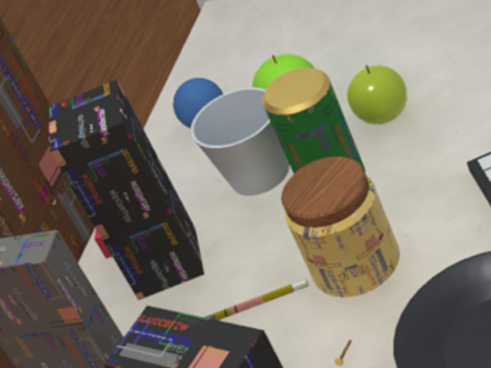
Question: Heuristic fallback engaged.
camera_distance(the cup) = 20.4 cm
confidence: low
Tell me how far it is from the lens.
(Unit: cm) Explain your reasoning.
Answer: Real size ≈ 7.0 cm
Opposite edges: (206, 155), (275, 133)
Size in pixels = sqrt((275 - 206)^2 + (155 - 133)^2) = 72 px
Focal length ≈ 1280 px
Depth = focal length * real size / size in pixels = 1280 * 7.0 / 72 = 124.4 cm
